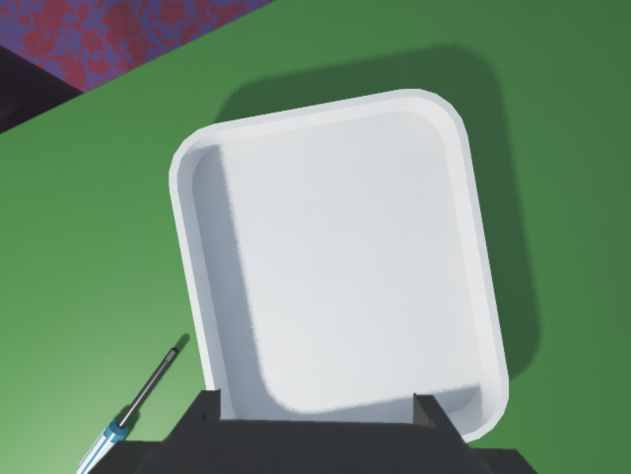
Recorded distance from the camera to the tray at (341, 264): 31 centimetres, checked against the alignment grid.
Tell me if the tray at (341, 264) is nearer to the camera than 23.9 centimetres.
no

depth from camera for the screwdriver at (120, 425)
approximately 30.6 centimetres

